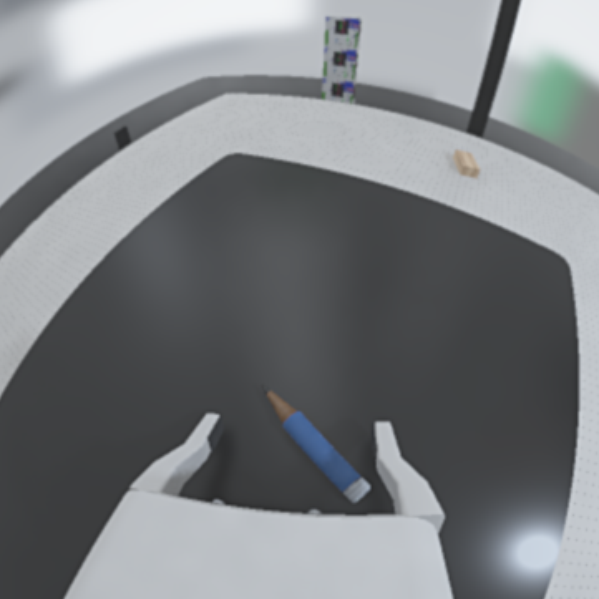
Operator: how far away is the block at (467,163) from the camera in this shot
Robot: Relative to the camera, the block at (467,163) sits at a depth of 0.342 m.
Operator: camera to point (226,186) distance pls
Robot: Relative to the camera, point (226,186) sits at a depth of 0.336 m.
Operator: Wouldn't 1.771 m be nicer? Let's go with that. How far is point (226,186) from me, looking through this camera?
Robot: The range from the camera to point (226,186) is 0.336 m.
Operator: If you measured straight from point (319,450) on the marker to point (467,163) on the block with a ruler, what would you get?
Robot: The Euclidean distance from point (319,450) on the marker to point (467,163) on the block measures 0.381 m.
